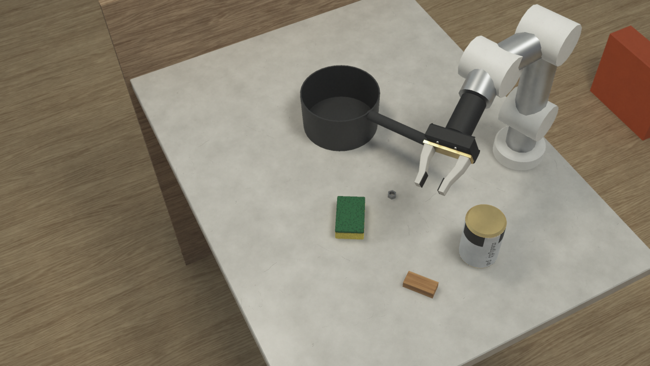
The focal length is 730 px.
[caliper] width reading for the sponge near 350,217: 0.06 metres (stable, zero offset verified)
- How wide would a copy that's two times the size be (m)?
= 0.12
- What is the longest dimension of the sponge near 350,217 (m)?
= 0.1
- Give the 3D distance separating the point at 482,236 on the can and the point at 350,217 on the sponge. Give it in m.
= 0.28
